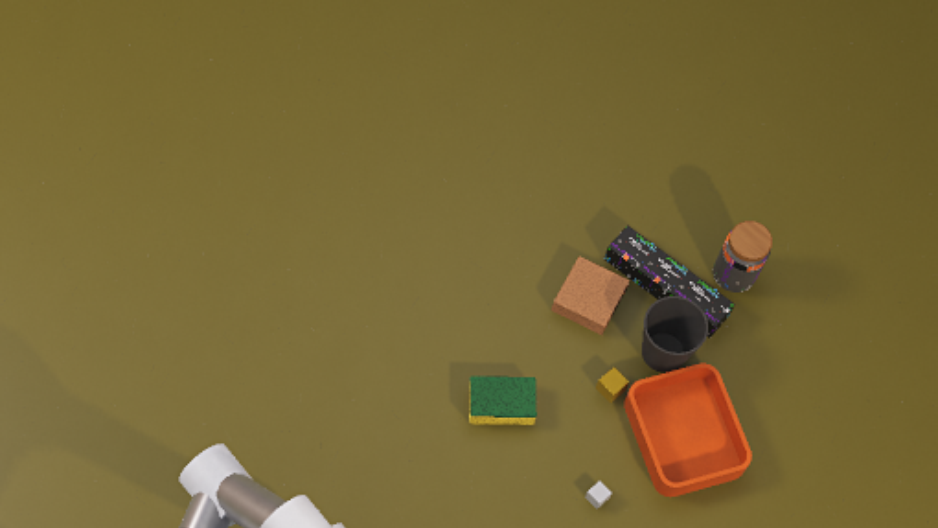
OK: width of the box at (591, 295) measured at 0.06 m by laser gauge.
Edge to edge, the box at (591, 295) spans 0.06 m.
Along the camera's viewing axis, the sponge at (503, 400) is 1.78 m out.
